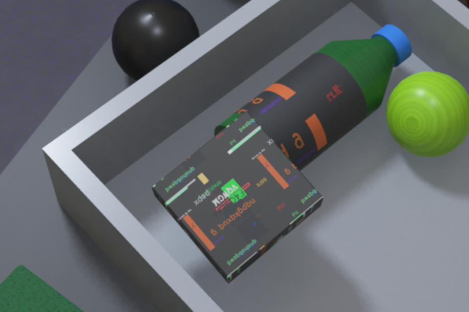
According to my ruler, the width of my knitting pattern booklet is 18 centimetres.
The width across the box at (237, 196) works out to 8.2 centimetres.
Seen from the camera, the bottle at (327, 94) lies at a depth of 76.8 centimetres.
